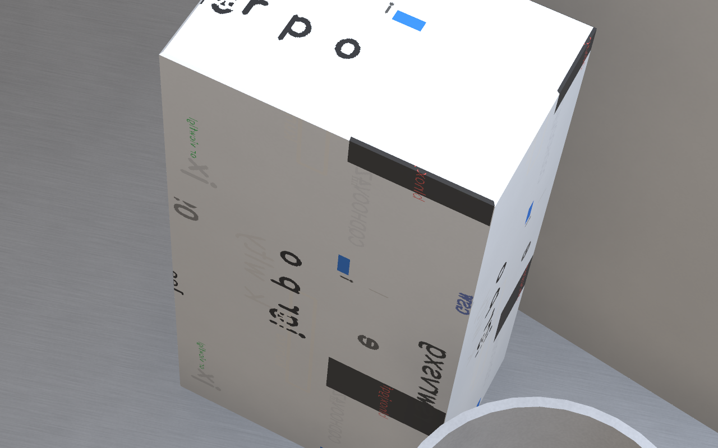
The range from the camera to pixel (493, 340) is 519 mm.
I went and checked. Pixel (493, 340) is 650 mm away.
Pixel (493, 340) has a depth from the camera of 650 mm.
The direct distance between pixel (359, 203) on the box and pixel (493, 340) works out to 143 mm.
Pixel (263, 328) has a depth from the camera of 627 mm.
